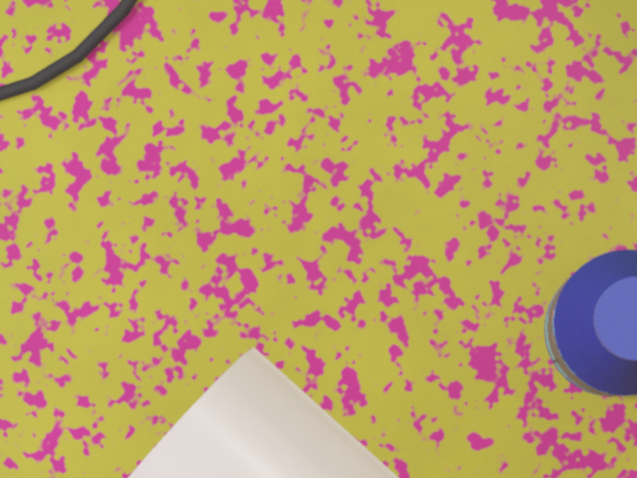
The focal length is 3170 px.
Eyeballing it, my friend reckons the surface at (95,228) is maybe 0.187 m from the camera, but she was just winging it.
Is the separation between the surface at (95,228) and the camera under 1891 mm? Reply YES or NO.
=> YES.
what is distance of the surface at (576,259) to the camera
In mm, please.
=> 1303 mm.
